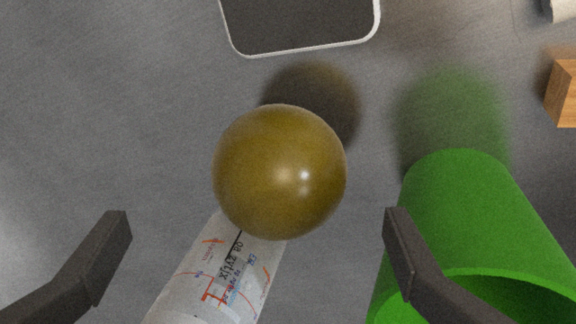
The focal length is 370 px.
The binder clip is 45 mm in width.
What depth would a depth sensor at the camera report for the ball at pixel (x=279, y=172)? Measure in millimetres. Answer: 150 mm.
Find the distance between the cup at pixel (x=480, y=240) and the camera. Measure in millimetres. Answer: 121 mm.
